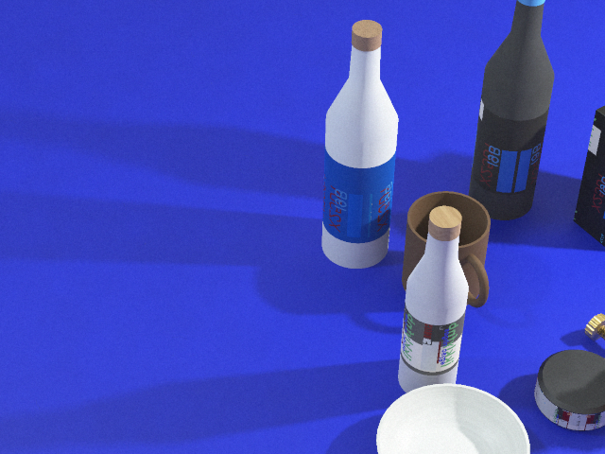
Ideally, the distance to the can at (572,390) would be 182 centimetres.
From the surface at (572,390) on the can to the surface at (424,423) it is 15 centimetres.
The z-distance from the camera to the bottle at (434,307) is 134 centimetres.
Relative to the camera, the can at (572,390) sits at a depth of 140 centimetres.
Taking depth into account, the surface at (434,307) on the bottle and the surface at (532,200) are 35 centimetres apart.
